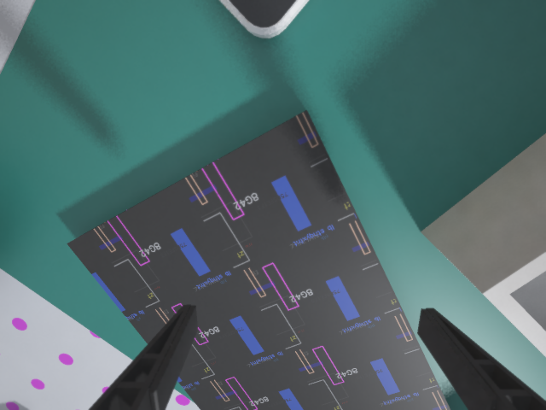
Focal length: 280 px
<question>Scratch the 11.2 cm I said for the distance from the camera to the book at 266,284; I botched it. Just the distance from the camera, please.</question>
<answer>13.8 cm</answer>
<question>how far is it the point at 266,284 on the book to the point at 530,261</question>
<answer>9.8 cm</answer>
